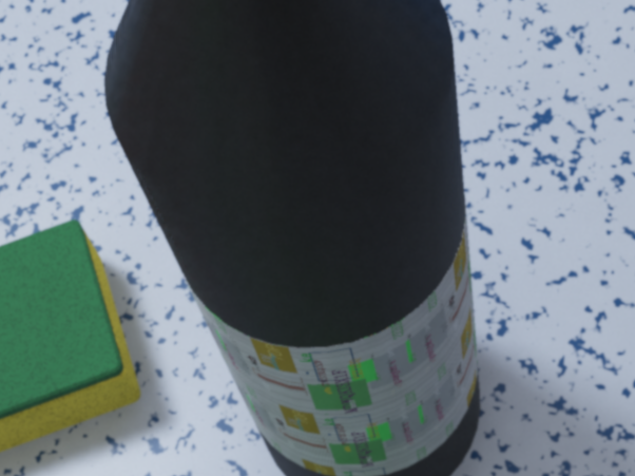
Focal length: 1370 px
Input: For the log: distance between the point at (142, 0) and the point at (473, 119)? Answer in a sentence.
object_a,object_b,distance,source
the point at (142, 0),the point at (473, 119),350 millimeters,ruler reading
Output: It comes to 350 millimeters.
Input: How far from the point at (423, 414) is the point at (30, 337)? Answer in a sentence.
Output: I get 195 millimeters.
